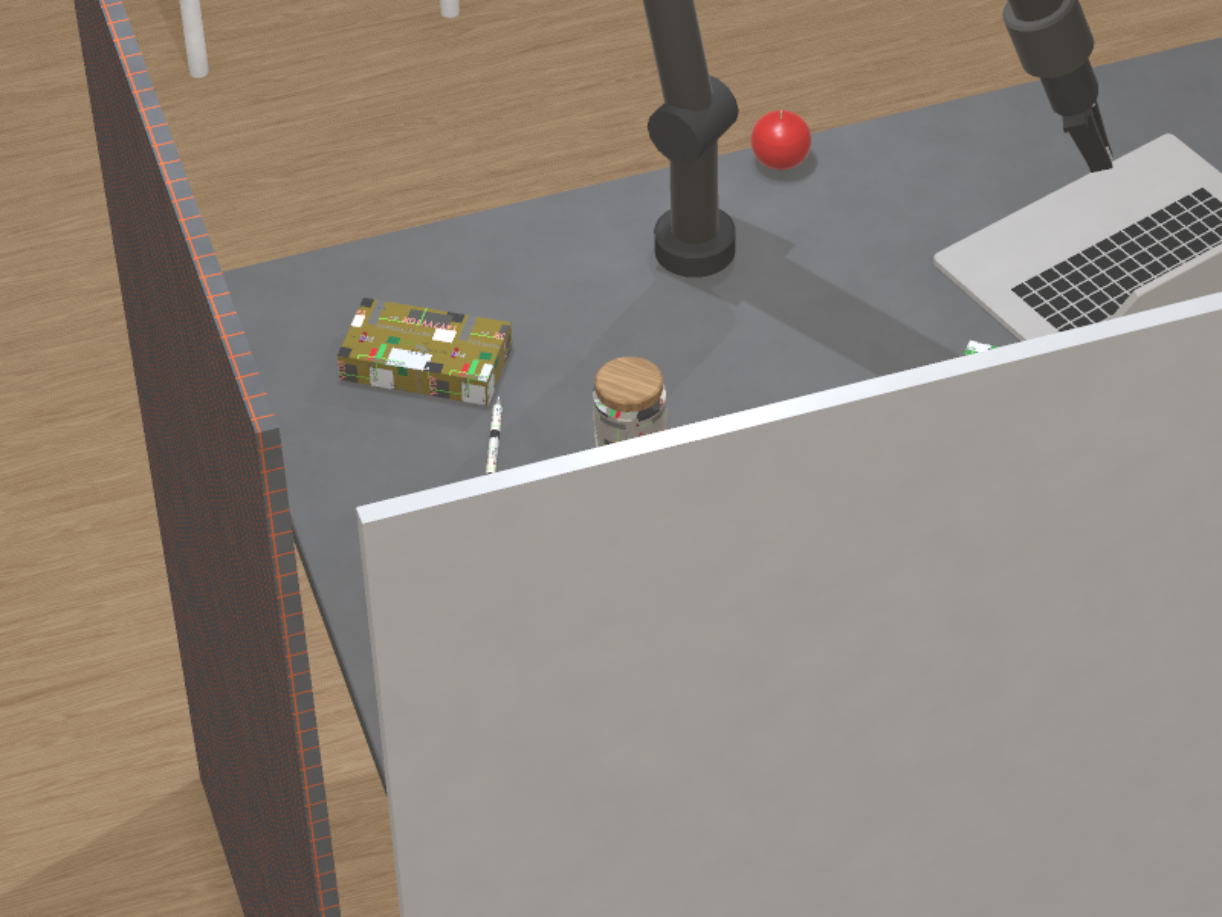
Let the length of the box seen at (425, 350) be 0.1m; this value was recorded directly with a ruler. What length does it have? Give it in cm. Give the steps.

True size = 10.0 cm (from the question)
No estimate is needed, so the answer is 10.0 cm.
